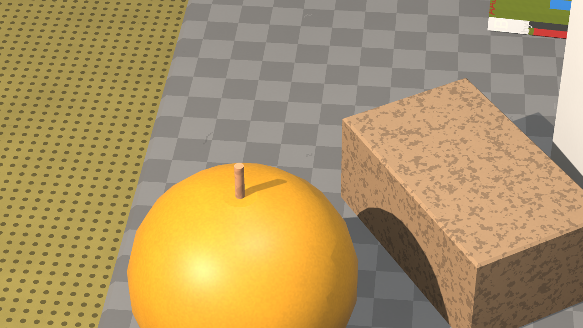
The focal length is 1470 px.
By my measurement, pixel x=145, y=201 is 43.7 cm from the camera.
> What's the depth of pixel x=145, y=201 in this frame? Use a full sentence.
The z-distance from the camera to pixel x=145, y=201 is 43.7 cm.
